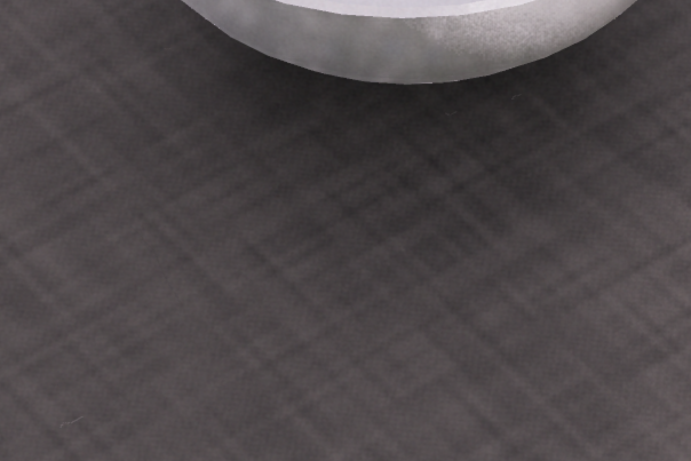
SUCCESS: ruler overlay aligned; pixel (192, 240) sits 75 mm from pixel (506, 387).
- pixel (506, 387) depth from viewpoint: 929 mm
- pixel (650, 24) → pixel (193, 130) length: 100 mm
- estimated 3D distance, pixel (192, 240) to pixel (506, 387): 75 mm
